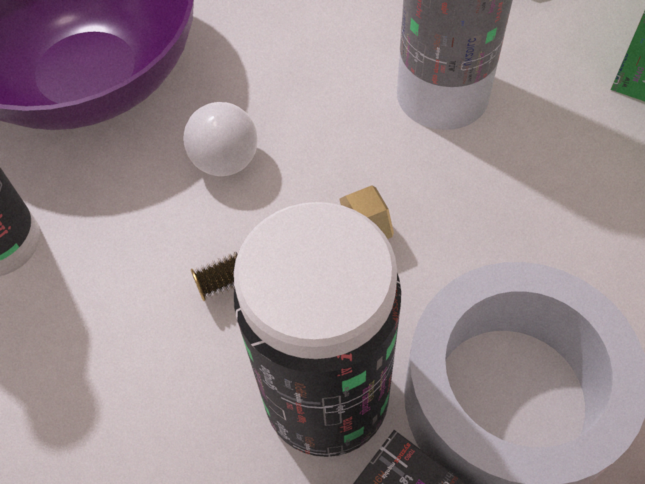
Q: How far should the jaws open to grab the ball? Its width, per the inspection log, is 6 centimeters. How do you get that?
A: Real size = 6.0 cm (your figure)
There's nothing to calculate: the width is 6.0 cm.
